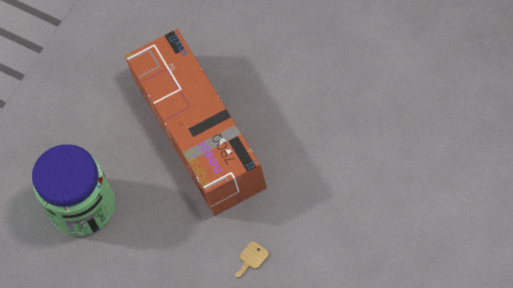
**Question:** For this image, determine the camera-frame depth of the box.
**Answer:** 1.82 m

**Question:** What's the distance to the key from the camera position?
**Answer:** 1.83 m

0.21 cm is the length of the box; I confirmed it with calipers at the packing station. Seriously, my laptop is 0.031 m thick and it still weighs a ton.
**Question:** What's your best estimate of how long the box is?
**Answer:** About 0.21 m, going by the photo. Is 0.21 cm a typo?

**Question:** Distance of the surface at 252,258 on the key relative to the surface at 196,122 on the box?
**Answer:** 0.17 m

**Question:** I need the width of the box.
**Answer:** 0.07 m

